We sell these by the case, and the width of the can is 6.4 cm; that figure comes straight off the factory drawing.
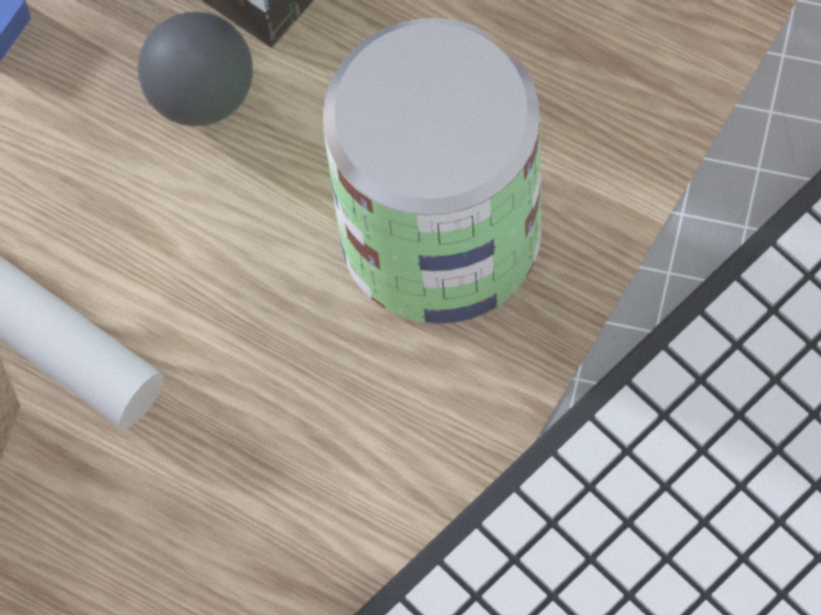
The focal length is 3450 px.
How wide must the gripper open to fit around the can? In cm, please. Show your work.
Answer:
Physical size: about 6.4 cm (from the question)
There's nothing to calculate: the width is 6.4 cm.
